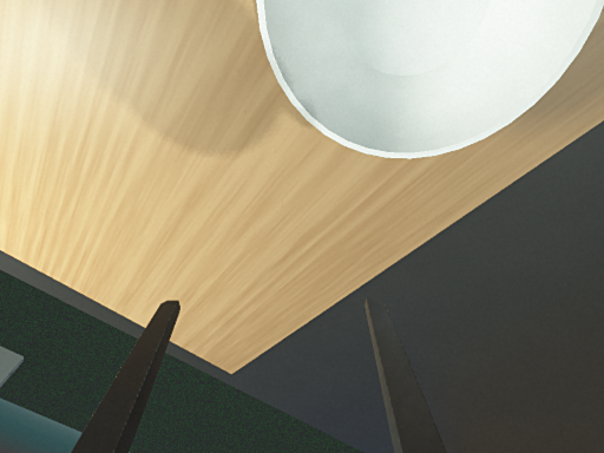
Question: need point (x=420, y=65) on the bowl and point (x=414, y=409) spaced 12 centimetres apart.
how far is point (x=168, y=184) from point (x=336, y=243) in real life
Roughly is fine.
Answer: 14 centimetres

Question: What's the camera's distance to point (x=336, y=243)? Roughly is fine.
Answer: 27 centimetres

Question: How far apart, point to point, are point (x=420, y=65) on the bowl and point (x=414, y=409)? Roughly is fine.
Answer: 16 centimetres

